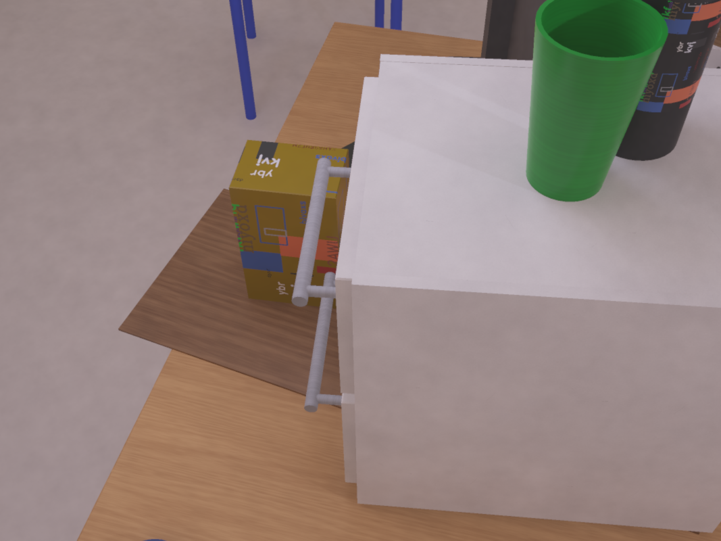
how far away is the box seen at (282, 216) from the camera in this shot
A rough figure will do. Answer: 29 inches
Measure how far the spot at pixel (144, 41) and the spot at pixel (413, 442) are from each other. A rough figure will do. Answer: 81 inches
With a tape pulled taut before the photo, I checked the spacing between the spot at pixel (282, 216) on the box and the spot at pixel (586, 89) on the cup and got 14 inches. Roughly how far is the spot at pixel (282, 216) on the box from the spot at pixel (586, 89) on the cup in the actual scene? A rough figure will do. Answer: 14 inches
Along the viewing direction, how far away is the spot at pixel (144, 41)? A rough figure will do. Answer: 94 inches
